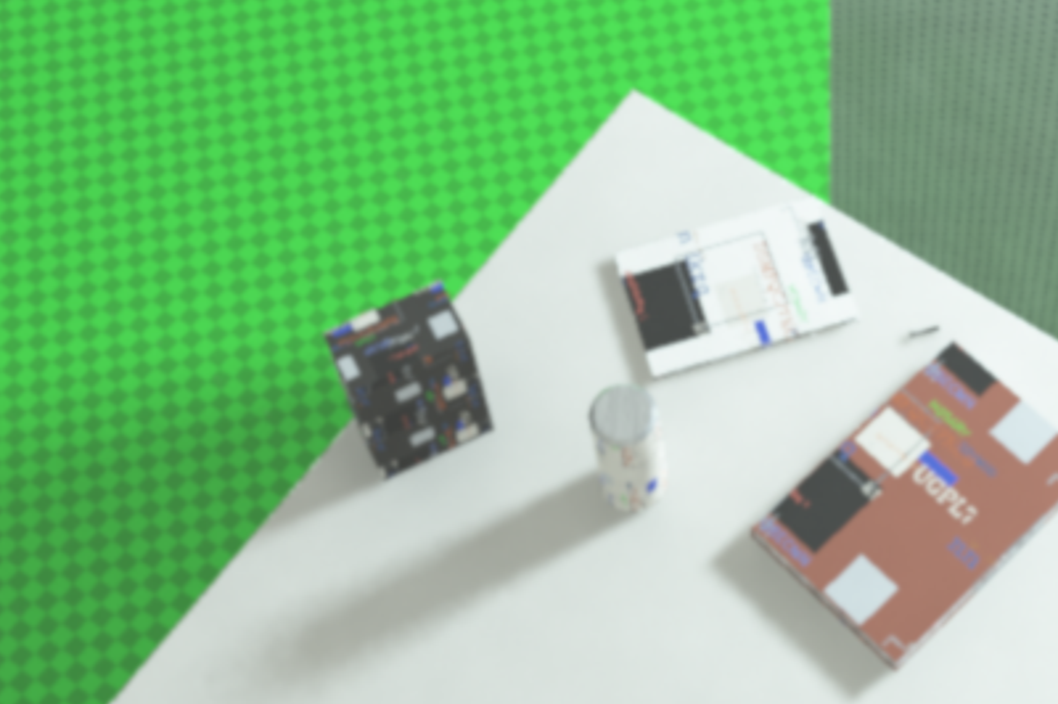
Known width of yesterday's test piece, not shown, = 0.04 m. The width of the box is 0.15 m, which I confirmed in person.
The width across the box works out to 0.15 m.
